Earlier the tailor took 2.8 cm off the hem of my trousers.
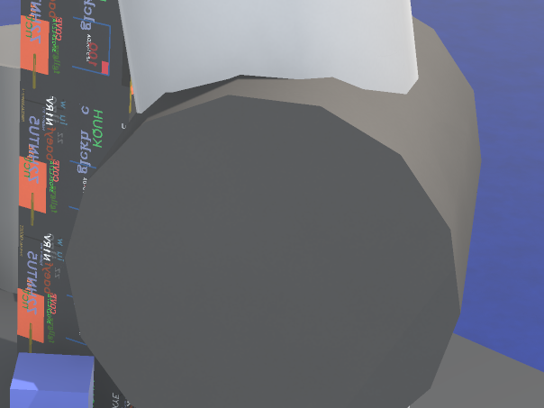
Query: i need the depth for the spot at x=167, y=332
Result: 40.3 cm
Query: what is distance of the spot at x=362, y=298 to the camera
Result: 39.2 cm
